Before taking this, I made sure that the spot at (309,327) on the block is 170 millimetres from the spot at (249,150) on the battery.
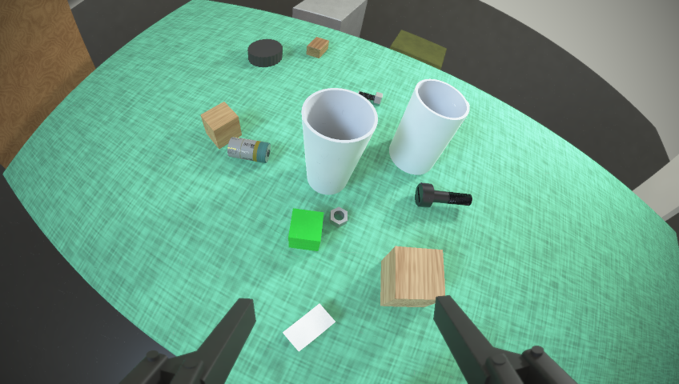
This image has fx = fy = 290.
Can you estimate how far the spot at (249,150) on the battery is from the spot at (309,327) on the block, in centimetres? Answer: 17 centimeters
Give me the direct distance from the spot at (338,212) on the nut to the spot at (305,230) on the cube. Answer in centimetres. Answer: 4.6 centimeters
